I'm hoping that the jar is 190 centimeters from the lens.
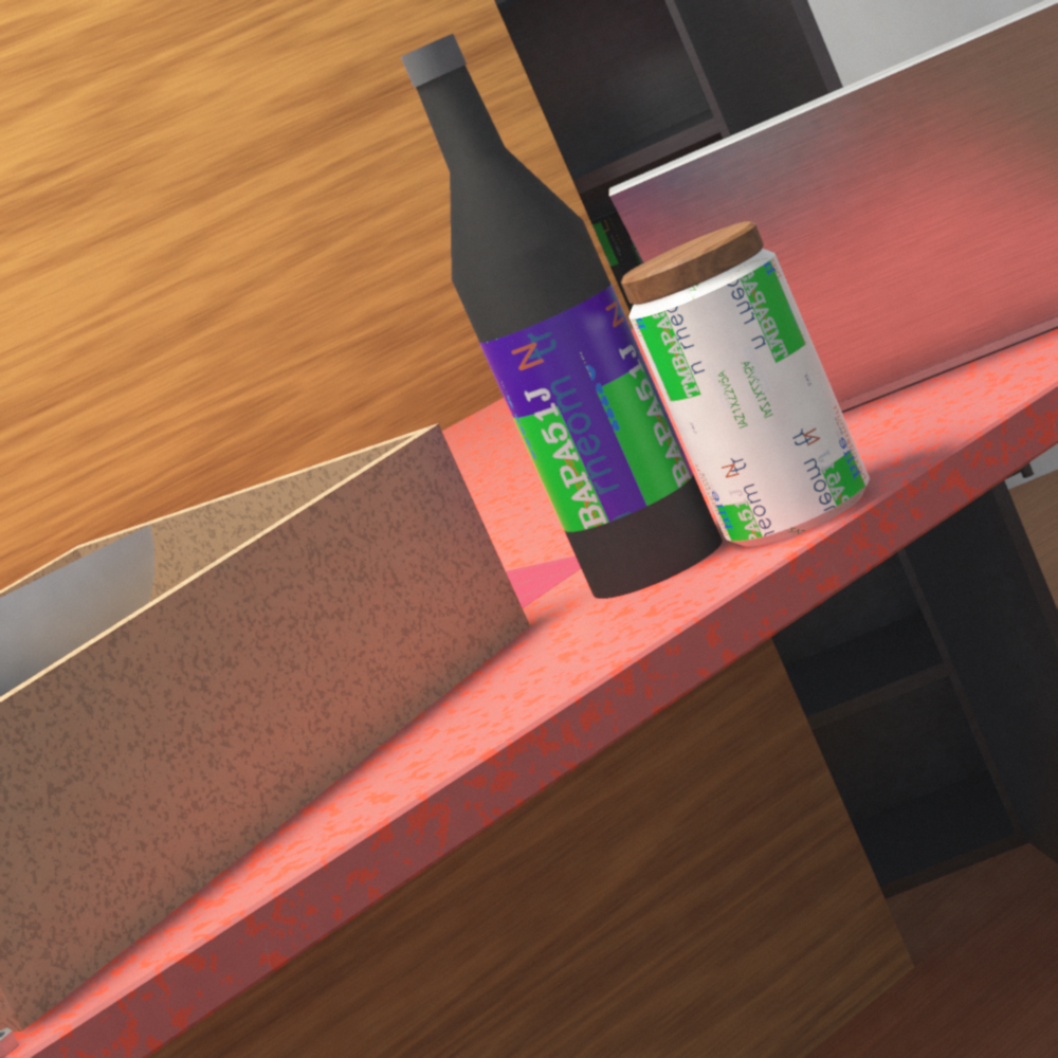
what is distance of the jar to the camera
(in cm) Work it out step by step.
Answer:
Actual size ≈ 15.8 cm
Edges: (684, 244), (807, 530)
Size in the image = √((807 - 684)² + (530 - 244)²) = 311 px
Focal length ≈ 2360 px
Depth = focal length · actual size / size in the image = 2360 · 15.8 / 311 = 119.9 cm
